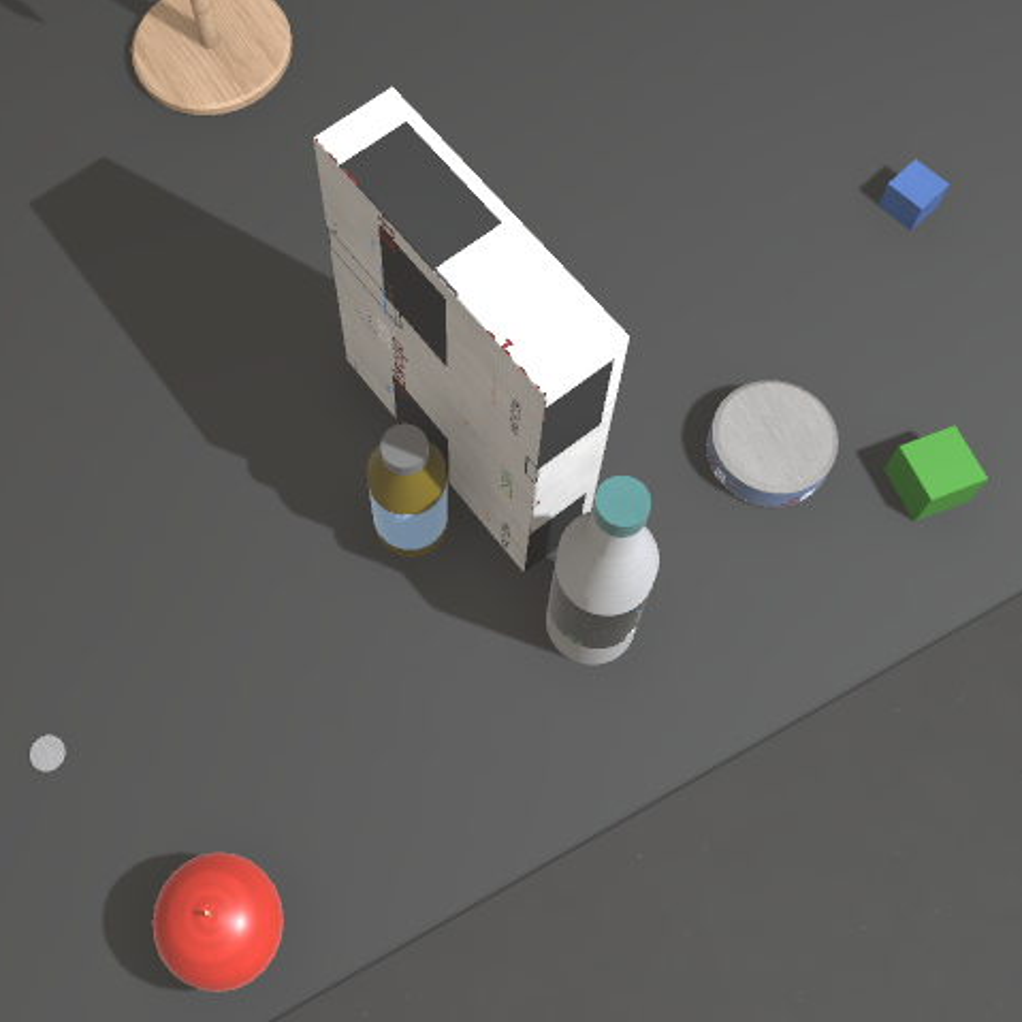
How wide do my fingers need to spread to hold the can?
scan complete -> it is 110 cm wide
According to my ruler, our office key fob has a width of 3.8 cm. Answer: I think there's been a mix-up: it looks like 8.2 cm, not 110 cm.
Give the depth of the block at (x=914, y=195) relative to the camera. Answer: About 110.9 cm.
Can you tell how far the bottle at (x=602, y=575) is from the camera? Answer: Around 86.3 cm.
